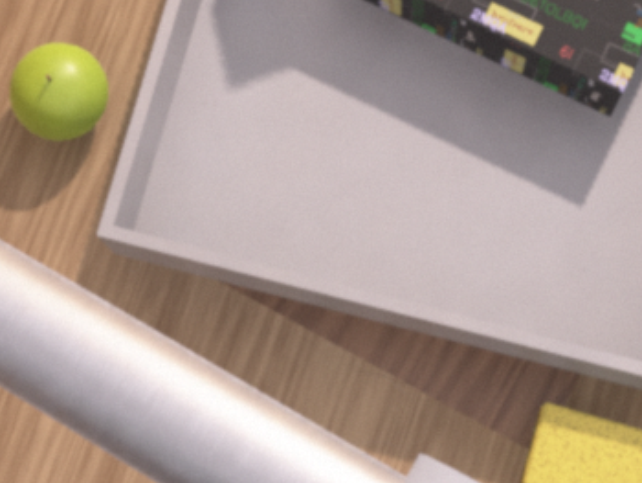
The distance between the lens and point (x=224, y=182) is 123.4 centimeters.
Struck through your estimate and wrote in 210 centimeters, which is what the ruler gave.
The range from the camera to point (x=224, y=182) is 210 centimeters.
